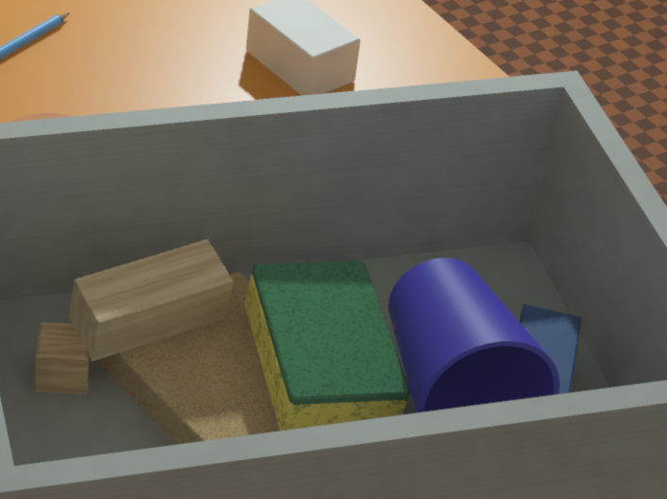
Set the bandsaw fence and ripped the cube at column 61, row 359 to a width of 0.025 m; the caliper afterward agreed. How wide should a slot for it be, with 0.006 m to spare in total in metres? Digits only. 0.031
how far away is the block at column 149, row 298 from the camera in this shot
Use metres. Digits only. 0.868
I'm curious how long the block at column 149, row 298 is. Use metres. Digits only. 0.077
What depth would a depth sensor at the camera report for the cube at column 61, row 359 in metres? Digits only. 0.873
